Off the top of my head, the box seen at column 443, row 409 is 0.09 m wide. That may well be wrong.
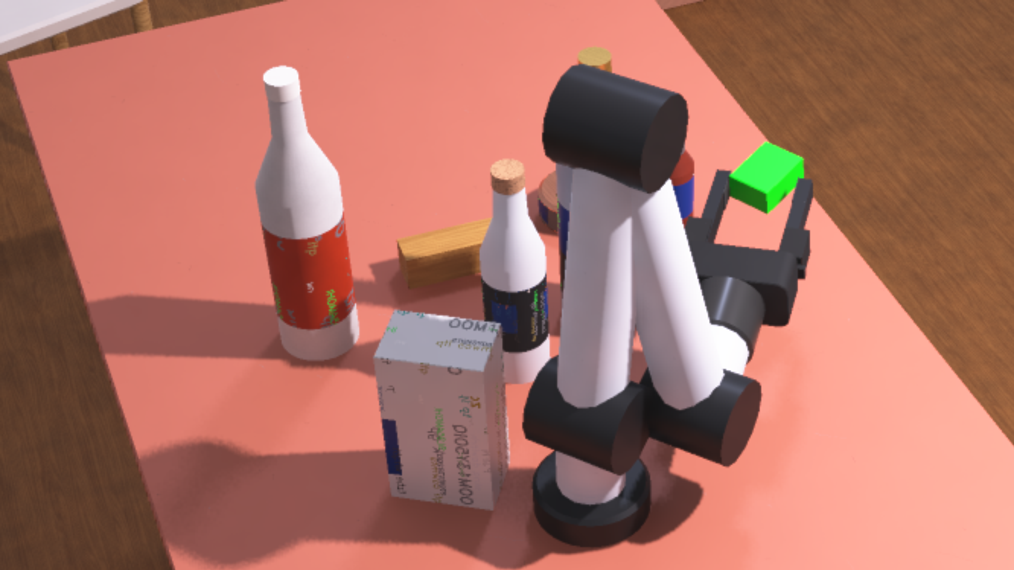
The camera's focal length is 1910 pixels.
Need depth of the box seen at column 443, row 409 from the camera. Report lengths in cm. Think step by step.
Actual size ≈ 10.8 cm
Opposite edges: (381, 414), (506, 405)
Size in the image = √((506 − 381)² + (414 − 405)²) = 125 px
Distance = focal length × actual size ÷ size in the image = 1910 × 10.8 ÷ 125 = 165.0 cm
